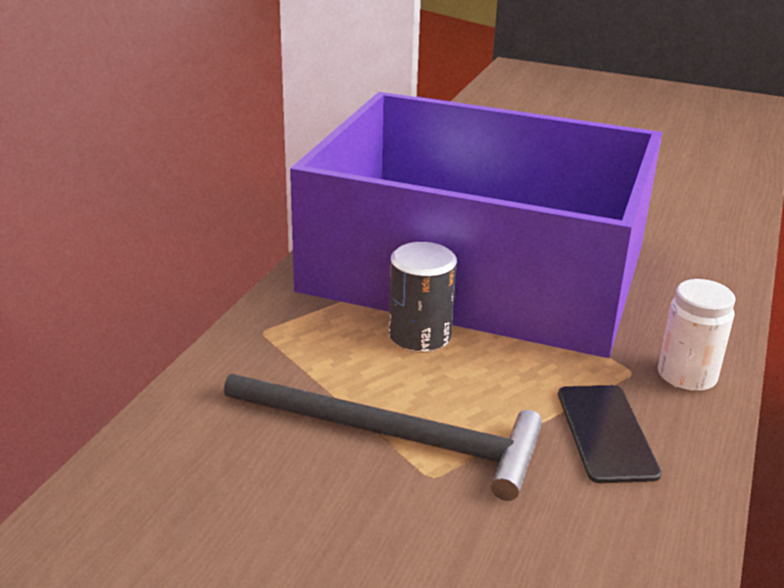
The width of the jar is 0.063 m.
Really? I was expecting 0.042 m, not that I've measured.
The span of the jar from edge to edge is 0.063 m.
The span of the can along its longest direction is 0.126 m.
